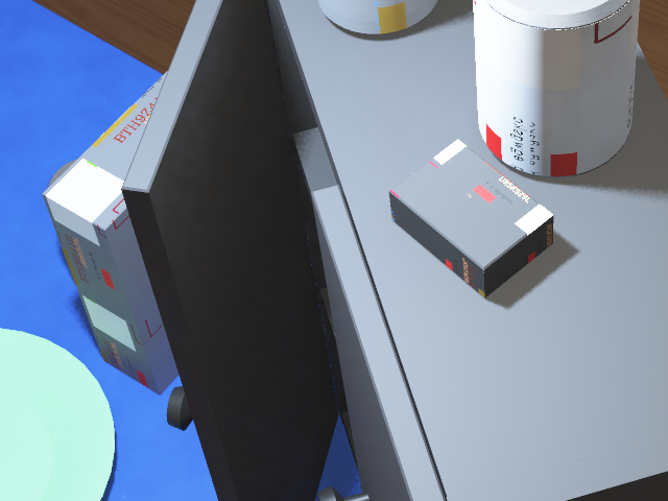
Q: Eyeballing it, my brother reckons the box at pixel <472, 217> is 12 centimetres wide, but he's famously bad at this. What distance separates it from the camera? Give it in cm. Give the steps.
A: True span: about 6.7 cm
Endpoints: (417, 170), (527, 263)
Span in the image = sqrt((527 - 417)^2 + (263 - 170)^2) = 144 px
Focal length: about 1750 px
Distance = focal length * true span / span in the image = 1750 * 6.7 / 144 = 81.4 cm
